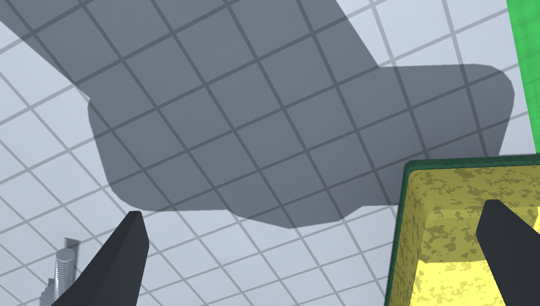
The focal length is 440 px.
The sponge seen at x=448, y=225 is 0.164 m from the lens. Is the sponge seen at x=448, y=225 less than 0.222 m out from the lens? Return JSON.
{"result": true}
